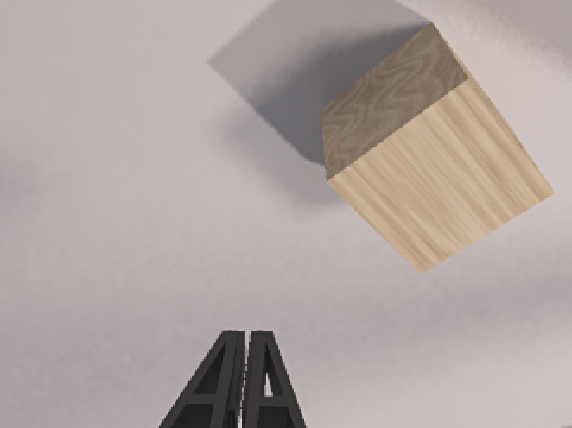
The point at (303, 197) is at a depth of 0.22 metres.
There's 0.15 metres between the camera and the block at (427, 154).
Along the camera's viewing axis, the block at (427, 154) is 0.15 metres out.
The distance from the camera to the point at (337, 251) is 0.228 metres.
